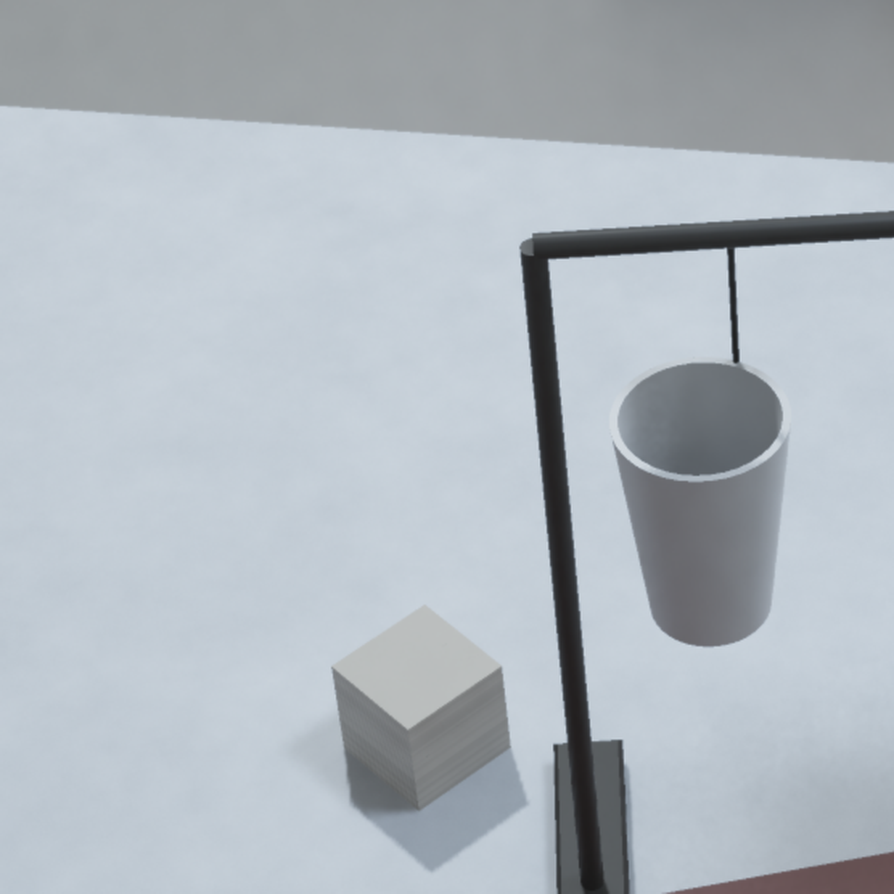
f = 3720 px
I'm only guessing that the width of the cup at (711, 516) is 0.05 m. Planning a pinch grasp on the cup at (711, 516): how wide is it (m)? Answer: 0.06 m
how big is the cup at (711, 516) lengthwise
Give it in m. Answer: 0.11 m
